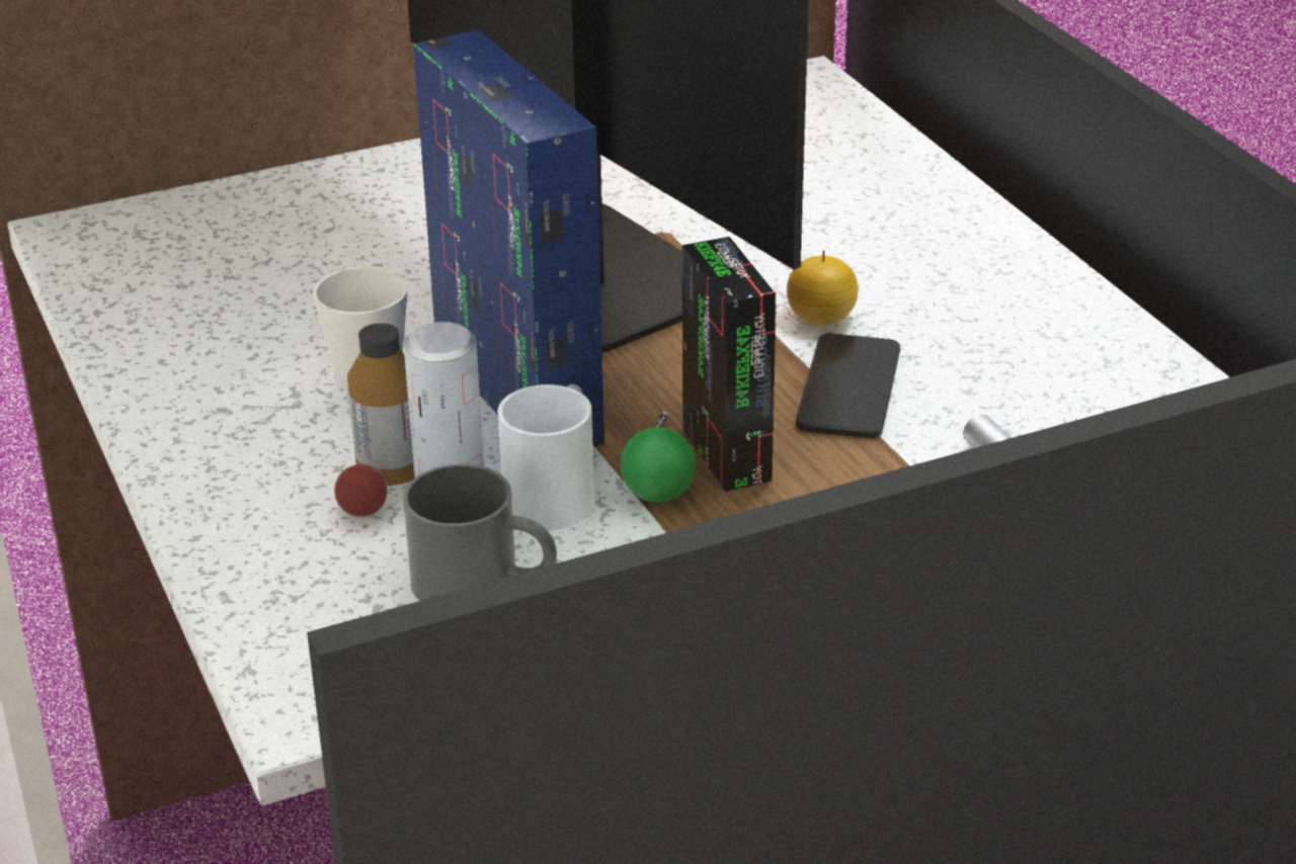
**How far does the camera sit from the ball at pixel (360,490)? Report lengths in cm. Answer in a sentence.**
The distance between the lens and the ball at pixel (360,490) is 167 centimeters.

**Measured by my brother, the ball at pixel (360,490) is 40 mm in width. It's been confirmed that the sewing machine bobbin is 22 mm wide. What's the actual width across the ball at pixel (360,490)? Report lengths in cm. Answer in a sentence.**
Measured across, the ball at pixel (360,490) comes to 4 centimeters.

